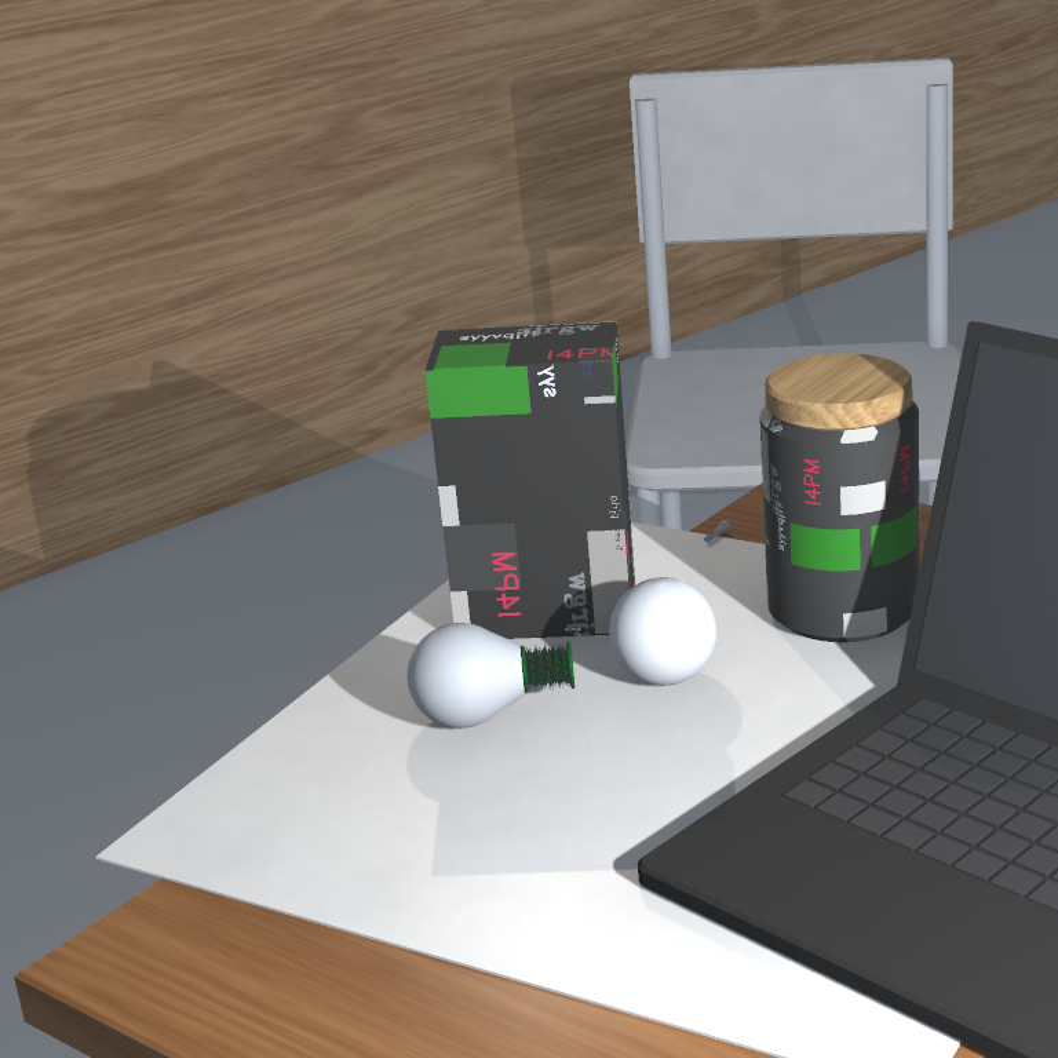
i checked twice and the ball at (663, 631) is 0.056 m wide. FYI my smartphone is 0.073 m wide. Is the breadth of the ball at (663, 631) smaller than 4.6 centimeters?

no

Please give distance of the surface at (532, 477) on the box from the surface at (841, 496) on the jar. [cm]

16.6

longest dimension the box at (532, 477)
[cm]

17.3

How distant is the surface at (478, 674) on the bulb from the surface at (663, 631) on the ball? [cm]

9.8

